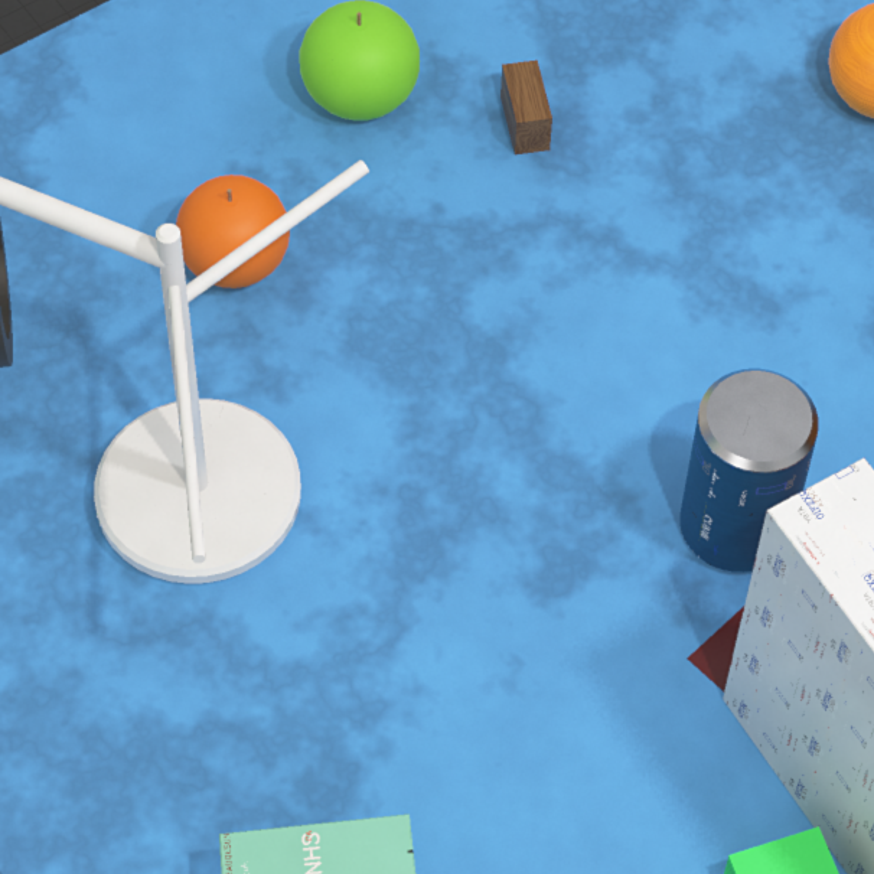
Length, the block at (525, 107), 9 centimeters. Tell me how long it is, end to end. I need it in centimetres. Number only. 9
